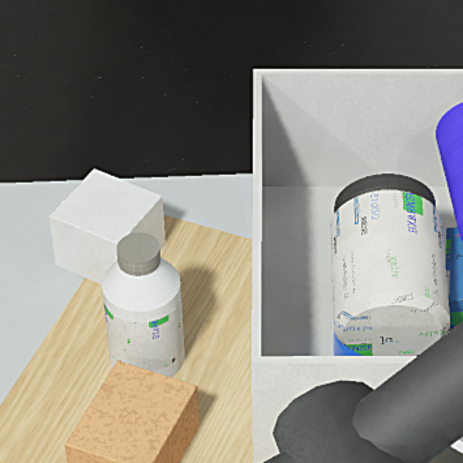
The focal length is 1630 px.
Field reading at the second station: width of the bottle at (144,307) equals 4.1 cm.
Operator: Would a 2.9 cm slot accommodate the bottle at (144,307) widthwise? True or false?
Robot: False
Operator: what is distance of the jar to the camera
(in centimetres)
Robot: 86.4
